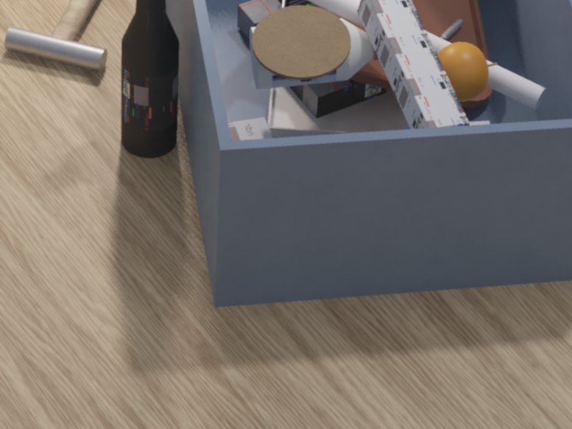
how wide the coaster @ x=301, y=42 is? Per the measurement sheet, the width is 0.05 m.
0.05 m
